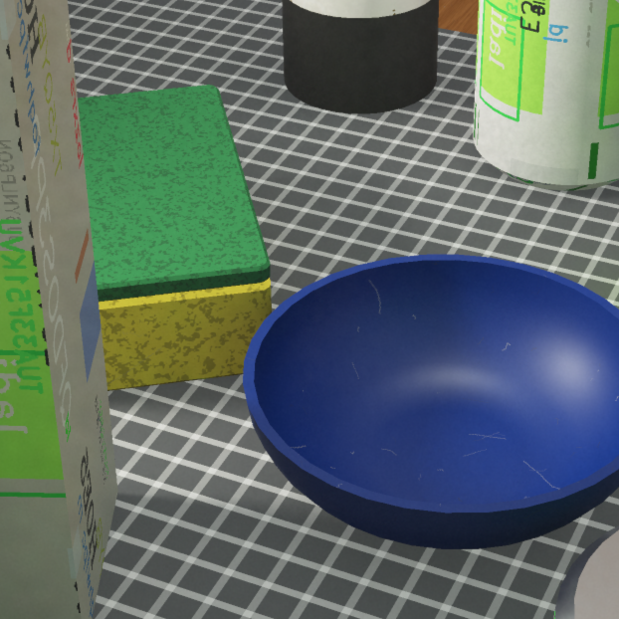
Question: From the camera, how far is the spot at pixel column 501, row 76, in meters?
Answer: Roughly 0.571 meters

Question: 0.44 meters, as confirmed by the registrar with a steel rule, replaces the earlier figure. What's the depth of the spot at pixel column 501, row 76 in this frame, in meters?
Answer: 0.44 meters

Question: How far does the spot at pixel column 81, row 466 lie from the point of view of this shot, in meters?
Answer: Roughly 0.314 meters

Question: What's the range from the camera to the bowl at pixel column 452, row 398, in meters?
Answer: Roughly 0.378 meters

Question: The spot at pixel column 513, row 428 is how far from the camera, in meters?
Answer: Roughly 0.369 meters

